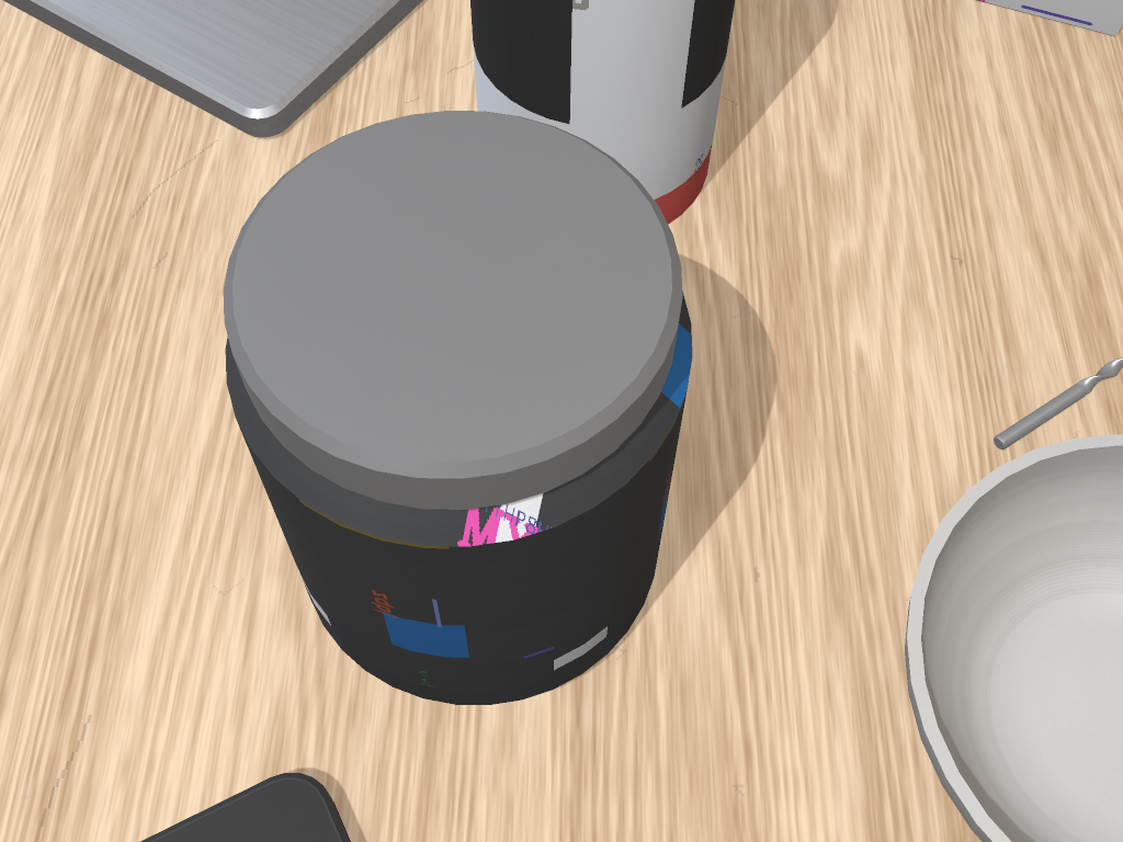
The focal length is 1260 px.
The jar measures 82 millimetres across.
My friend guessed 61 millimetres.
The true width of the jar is 82 millimetres.
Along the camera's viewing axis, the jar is 209 millimetres out.
